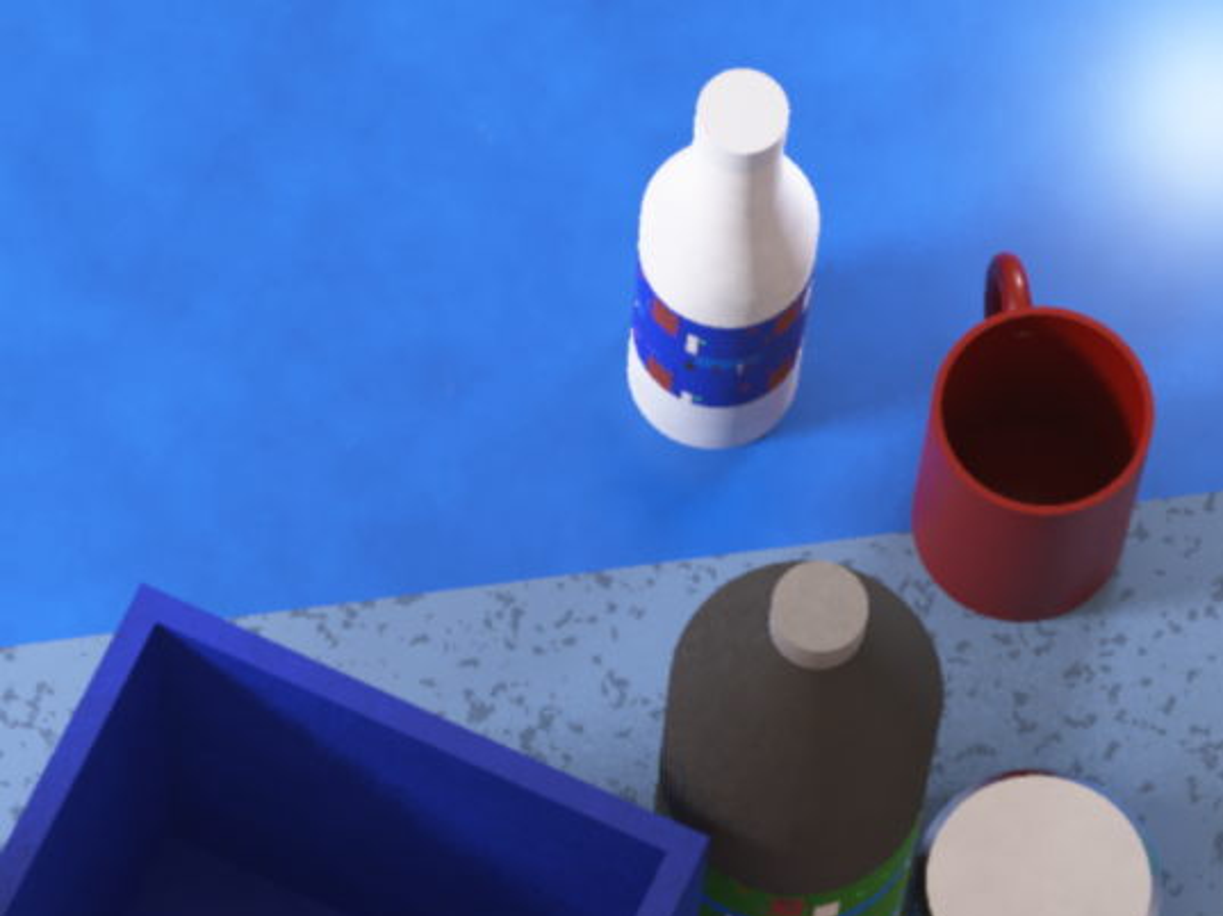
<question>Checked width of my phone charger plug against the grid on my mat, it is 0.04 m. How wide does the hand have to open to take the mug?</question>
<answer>0.07 m.</answer>
